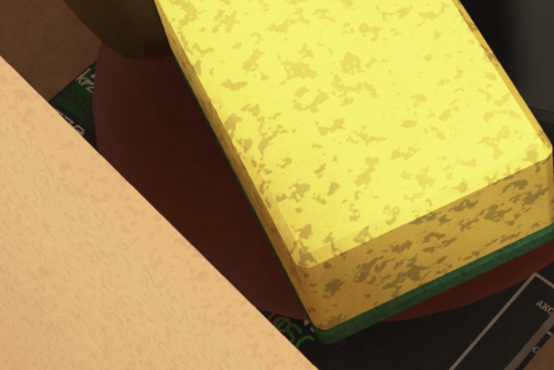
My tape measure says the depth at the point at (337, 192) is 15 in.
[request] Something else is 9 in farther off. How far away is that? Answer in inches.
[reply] That comes to 24 in.
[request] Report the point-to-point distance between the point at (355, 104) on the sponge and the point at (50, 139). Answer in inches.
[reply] It comes to 2.9 in.
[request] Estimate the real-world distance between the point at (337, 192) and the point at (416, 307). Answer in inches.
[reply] I get 3.9 in.
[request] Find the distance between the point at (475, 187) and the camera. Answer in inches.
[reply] The depth is 14.9 in.
